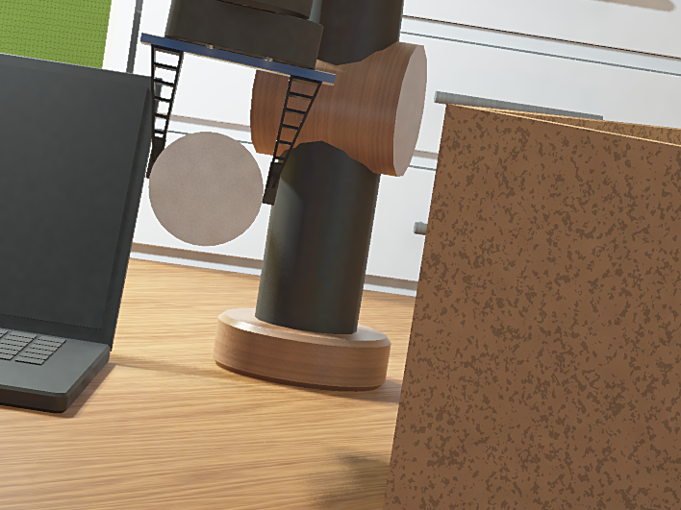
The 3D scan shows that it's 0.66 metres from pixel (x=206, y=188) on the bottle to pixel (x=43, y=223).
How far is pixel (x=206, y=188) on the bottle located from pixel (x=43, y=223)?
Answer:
0.66 metres
